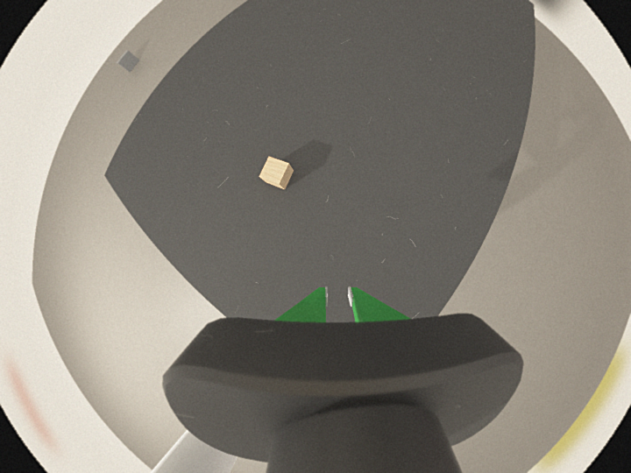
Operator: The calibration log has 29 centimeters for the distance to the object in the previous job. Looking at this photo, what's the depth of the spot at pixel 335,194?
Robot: About 24 centimeters.
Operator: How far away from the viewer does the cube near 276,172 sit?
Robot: About 23 centimeters.
